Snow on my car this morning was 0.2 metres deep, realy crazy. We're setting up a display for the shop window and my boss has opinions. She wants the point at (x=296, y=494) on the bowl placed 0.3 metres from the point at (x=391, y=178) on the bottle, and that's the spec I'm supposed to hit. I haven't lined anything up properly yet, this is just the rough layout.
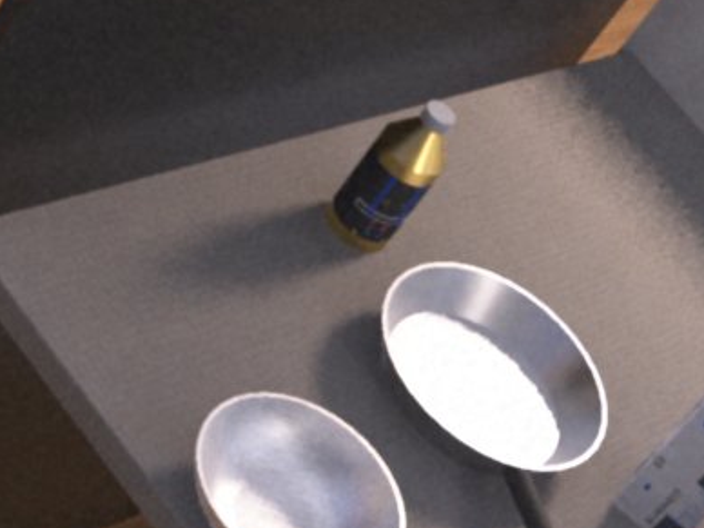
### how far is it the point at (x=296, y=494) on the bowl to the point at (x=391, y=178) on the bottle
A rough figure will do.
About 0.4 metres

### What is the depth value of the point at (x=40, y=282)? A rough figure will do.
About 2 metres

